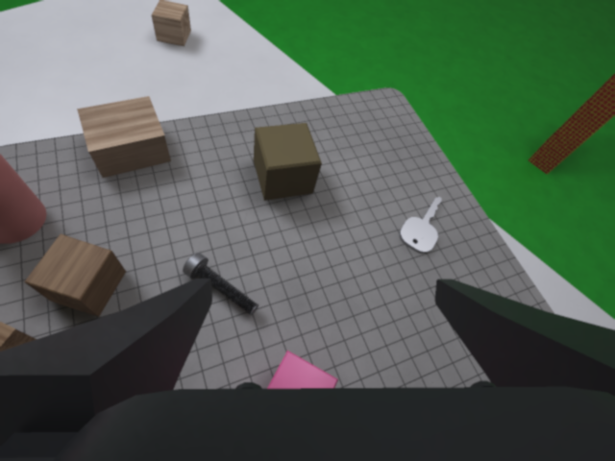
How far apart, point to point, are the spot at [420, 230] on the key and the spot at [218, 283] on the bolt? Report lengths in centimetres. 14.5 centimeters
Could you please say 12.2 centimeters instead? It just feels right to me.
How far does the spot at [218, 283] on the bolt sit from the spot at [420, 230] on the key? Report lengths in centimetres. 14.5 centimeters
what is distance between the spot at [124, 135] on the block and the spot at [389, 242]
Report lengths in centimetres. 19 centimeters
